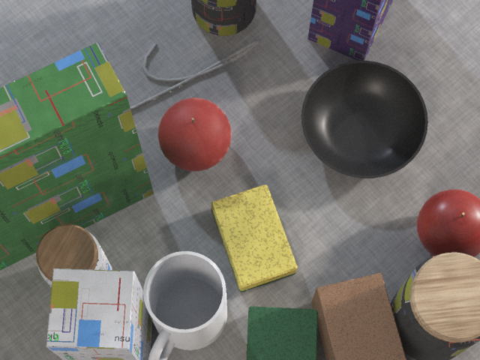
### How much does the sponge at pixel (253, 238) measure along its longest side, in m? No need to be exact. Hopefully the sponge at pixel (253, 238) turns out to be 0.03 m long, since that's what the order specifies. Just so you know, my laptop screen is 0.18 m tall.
0.1

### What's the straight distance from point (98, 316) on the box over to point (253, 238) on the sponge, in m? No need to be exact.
0.24

